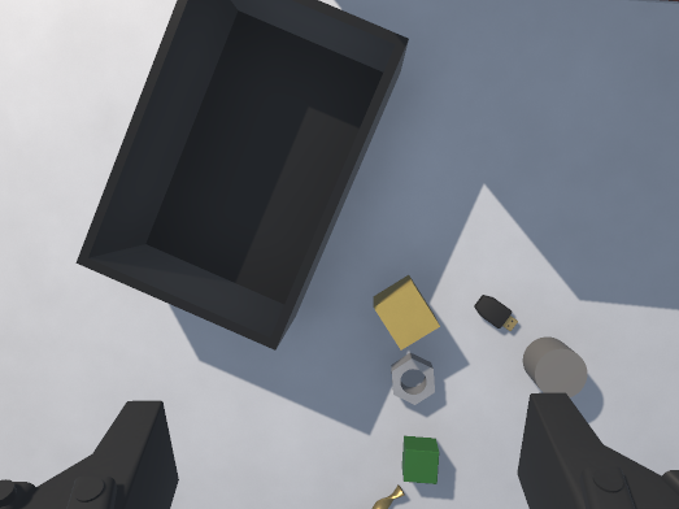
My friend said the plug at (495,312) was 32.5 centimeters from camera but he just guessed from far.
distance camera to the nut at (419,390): 36.5 centimeters
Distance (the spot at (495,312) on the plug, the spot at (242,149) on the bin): 18.7 centimeters
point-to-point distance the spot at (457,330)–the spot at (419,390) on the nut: 4.4 centimeters
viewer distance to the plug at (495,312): 35.9 centimeters
